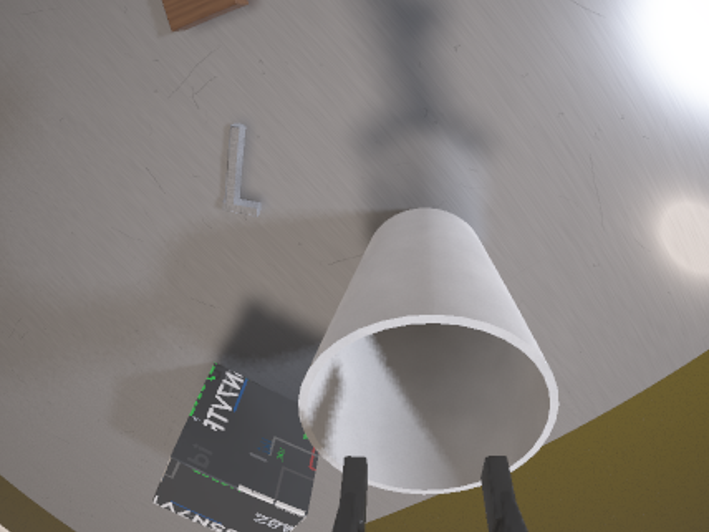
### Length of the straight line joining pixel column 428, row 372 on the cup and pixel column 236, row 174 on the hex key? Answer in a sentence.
A straight line from pixel column 428, row 372 on the cup to pixel column 236, row 174 on the hex key would be 0.134 m long.

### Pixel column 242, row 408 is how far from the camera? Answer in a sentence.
The distance from the camera to pixel column 242, row 408 is 0.286 m.

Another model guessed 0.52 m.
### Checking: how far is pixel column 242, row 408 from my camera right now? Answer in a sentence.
In camera coordinates, pixel column 242, row 408 has a depth of 0.286 m.

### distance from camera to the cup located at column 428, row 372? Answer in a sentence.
Relative to the camera, the cup located at column 428, row 372 sits at a depth of 0.226 m.

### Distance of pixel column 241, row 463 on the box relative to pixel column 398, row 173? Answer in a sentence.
A string stretched from pixel column 241, row 463 on the box to pixel column 398, row 173 would measure 0.18 m.

